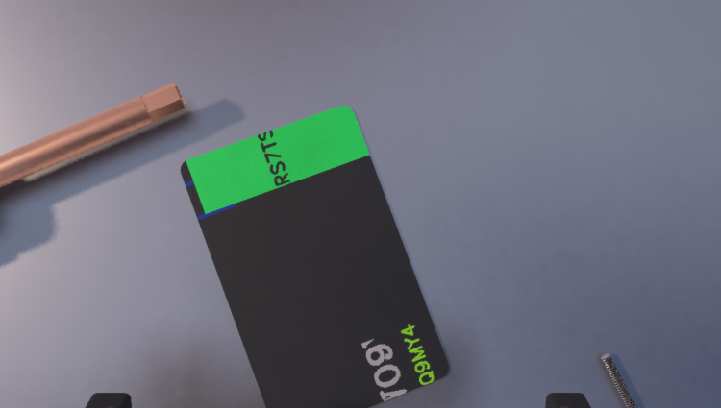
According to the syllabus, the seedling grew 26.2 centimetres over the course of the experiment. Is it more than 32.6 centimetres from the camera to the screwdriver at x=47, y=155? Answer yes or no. No
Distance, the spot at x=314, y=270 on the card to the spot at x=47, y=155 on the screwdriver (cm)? 8 centimetres or so.
